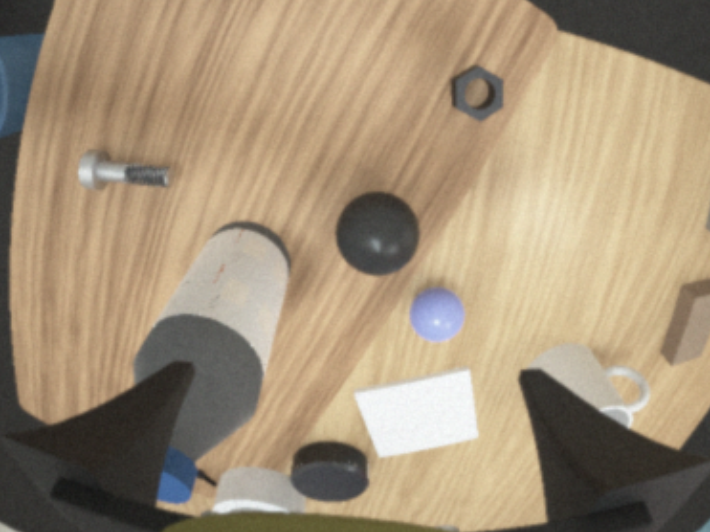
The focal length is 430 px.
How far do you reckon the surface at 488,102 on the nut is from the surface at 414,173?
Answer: Straight line: 7.2 cm.
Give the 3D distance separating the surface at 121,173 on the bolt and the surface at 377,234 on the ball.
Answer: Just about 18.7 cm.
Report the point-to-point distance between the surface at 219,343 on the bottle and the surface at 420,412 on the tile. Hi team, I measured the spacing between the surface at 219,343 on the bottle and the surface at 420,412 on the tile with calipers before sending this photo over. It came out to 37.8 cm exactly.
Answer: 37.8 cm, as you mentioned.
